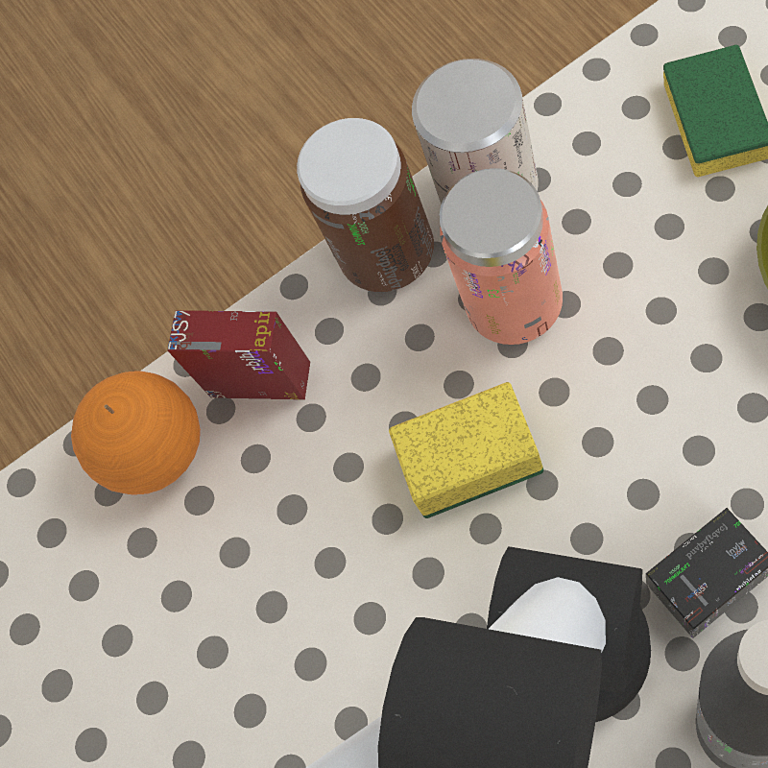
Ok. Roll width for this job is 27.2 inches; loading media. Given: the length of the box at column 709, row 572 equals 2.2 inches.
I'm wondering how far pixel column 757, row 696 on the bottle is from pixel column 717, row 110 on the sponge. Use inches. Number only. 15.2
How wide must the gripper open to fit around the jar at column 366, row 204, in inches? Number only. 2.2
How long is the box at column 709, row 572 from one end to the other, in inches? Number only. 2.2
